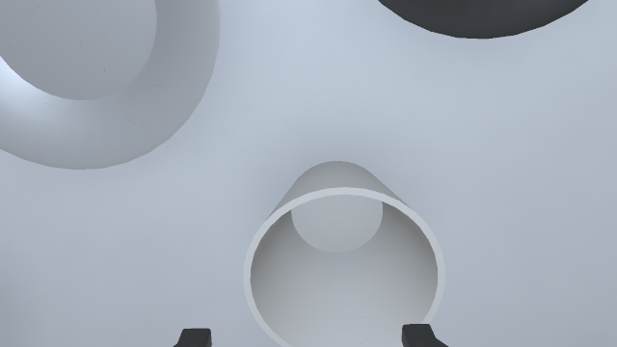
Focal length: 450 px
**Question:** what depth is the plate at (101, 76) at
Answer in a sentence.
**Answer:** Measured from the camera, the plate at (101, 76) is 23.5 centimeters away.

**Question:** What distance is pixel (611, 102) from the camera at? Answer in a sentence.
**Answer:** Along the camera's viewing axis, pixel (611, 102) is 23.7 centimeters out.

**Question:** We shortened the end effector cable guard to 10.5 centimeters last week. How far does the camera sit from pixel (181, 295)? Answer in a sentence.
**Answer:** Pixel (181, 295) is at a depth of 28 centimeters.

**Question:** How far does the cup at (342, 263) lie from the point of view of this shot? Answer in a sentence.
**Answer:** Along the camera's viewing axis, the cup at (342, 263) is 25.4 centimeters out.

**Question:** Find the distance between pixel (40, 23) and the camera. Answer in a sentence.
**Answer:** Pixel (40, 23) sits 22.8 centimeters from the camera.

